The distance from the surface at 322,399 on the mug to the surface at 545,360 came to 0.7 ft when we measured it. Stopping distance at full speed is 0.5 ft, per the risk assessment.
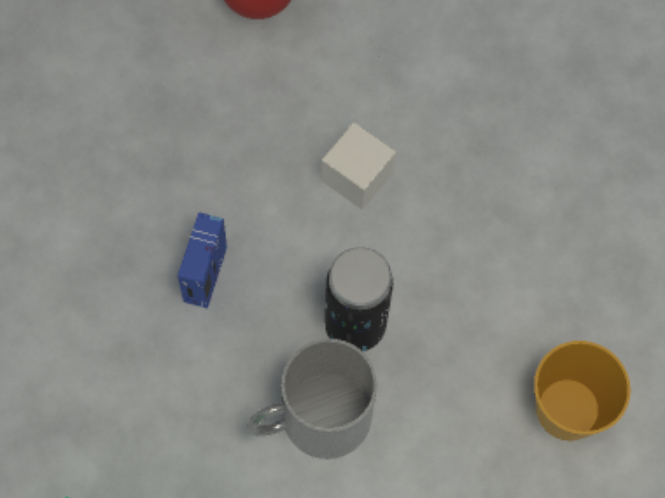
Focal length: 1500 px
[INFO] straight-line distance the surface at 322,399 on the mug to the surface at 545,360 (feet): 0.7
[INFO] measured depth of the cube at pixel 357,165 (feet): 4.7
